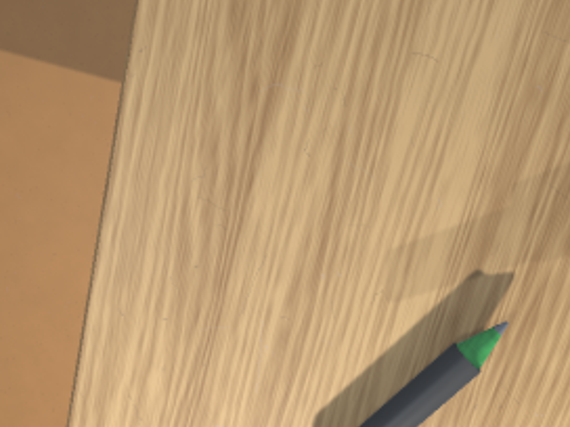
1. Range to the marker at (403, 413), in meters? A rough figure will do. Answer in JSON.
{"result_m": 0.26}
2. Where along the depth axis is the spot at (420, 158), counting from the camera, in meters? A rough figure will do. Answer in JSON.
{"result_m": 0.25}
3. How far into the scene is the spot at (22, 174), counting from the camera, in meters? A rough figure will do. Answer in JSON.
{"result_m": 1.25}
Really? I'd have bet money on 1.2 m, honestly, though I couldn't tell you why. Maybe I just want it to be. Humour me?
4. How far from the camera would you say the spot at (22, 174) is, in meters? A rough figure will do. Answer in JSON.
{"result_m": 1.25}
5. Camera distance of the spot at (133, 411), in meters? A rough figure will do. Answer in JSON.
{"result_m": 0.28}
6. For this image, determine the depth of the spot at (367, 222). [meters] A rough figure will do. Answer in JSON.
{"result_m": 0.26}
